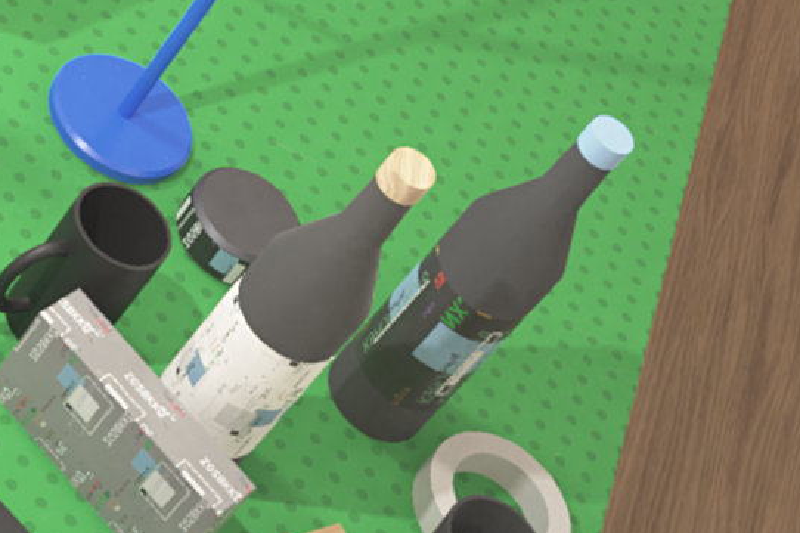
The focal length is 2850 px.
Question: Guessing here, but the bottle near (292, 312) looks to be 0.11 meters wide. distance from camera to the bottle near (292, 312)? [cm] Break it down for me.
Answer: Real size ≈ 7.4 cm
Edge pixels: (261, 251), (354, 331)
Size in pixels = √((354 − 261)² + (331 − 251)²) = 123 px
Distance = focal length × real size / size in pixels = 2850 × 7.4 / 123 = 171.5 cm
